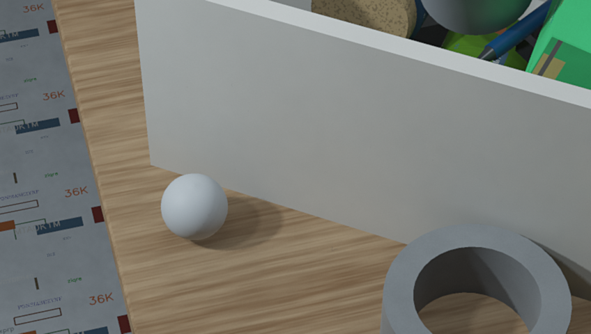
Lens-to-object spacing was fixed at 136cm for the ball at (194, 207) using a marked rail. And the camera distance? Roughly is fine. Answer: 136cm
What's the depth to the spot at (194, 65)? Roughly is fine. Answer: 133cm
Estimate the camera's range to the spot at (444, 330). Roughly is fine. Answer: 134cm
